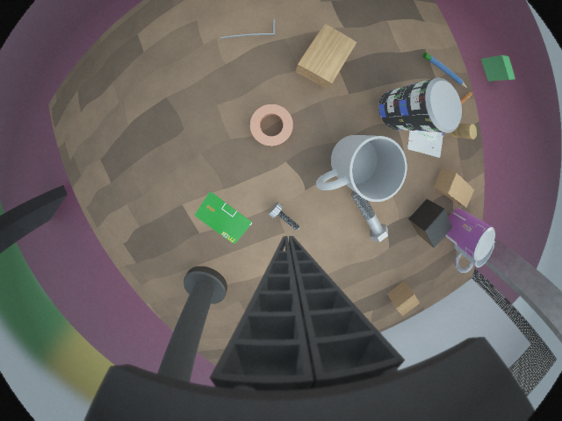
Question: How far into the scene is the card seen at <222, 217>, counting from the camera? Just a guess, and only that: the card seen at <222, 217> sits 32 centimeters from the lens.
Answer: roughly 32.2 centimeters

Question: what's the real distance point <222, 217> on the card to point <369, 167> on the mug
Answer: roughly 25.1 centimeters

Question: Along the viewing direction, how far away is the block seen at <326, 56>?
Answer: roughly 20.7 centimeters

